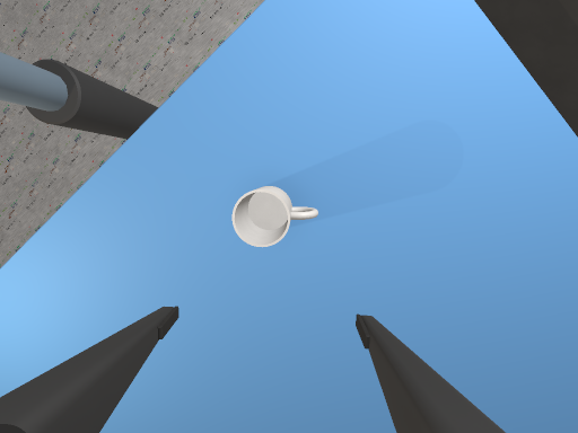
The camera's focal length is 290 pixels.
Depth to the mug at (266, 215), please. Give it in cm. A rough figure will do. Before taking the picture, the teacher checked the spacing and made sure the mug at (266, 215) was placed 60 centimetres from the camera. 60 centimetres
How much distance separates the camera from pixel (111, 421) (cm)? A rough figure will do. 69 centimetres
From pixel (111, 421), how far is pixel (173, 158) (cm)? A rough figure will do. 64 centimetres
